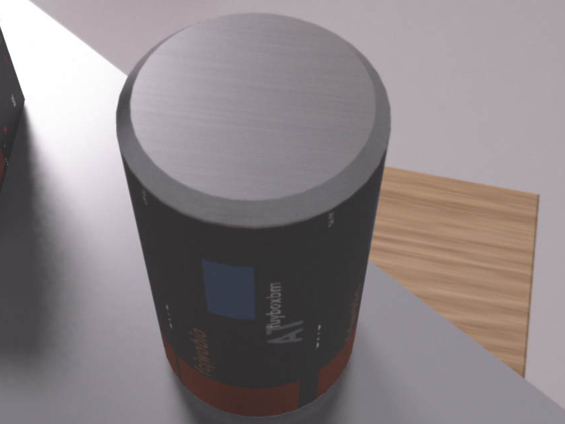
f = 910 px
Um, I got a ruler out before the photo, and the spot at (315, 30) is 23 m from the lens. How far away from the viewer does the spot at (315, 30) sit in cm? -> I think there's been a mix-up: it looks like 22.9 cm, not 23 m.
